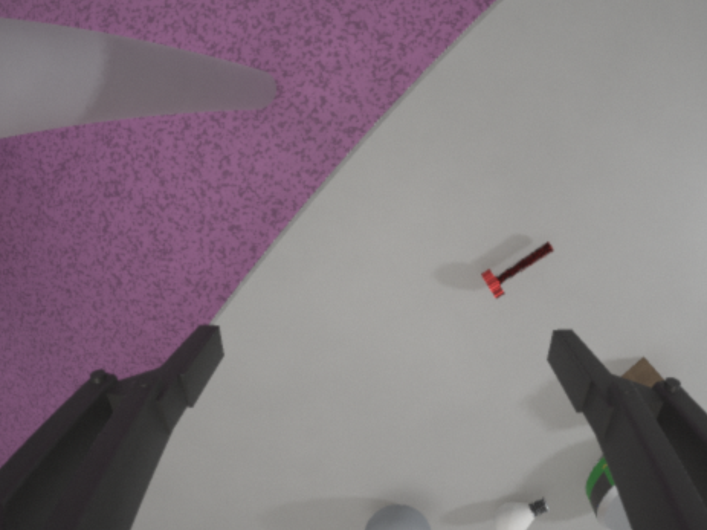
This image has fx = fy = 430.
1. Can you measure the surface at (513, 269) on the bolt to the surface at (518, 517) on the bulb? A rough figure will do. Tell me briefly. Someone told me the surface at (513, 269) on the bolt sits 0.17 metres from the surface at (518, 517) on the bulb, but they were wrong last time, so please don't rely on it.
Just about 0.18 metres.
